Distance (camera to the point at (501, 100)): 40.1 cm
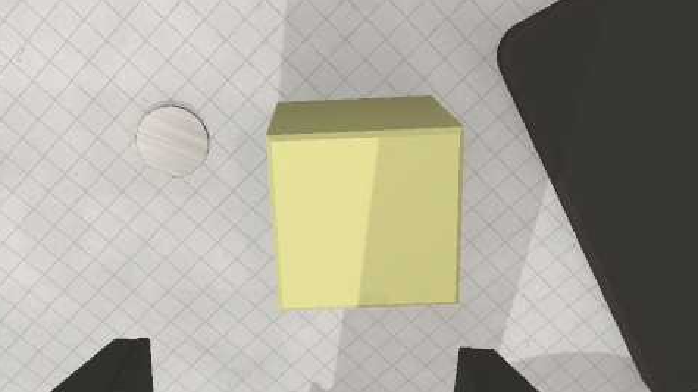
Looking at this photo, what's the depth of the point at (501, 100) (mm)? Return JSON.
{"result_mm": 401}
